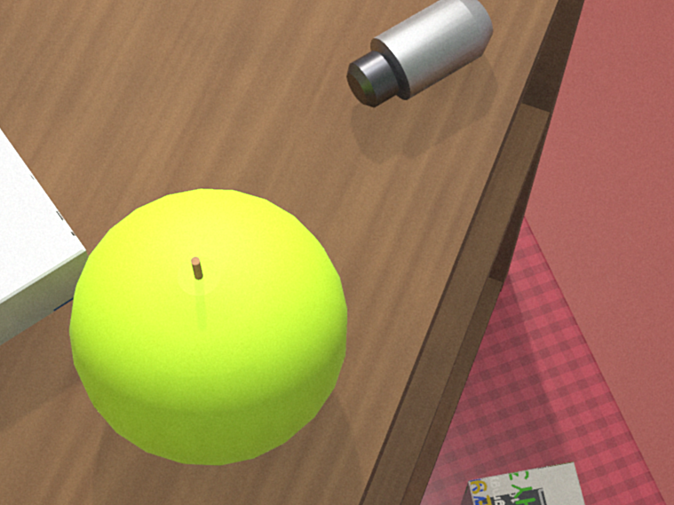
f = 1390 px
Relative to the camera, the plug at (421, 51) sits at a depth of 46.5 centimetres.
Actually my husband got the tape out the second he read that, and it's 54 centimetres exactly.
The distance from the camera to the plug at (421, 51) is 54 centimetres.
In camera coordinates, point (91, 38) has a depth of 57.4 centimetres.
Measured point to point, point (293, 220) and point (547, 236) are 156.9 centimetres apart.
